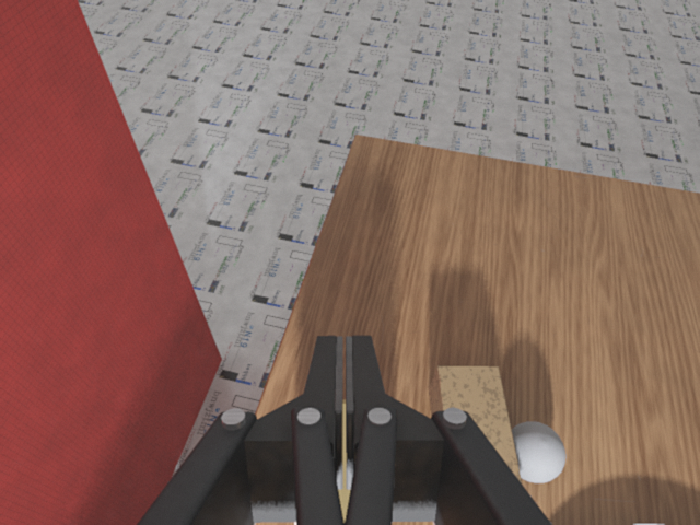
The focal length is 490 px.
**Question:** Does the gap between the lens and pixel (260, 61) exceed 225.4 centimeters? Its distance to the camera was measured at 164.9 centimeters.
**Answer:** No.

